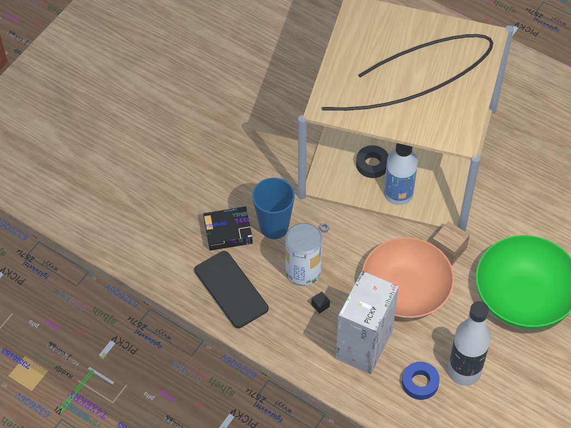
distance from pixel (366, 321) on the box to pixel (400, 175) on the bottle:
0.3 m.
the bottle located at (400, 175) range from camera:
2.5 m.
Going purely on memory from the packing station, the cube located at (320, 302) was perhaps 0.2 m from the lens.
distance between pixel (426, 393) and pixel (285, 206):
0.4 m.
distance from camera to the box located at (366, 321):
2.3 m.
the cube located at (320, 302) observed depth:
2.5 m.
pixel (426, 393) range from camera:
2.4 m.
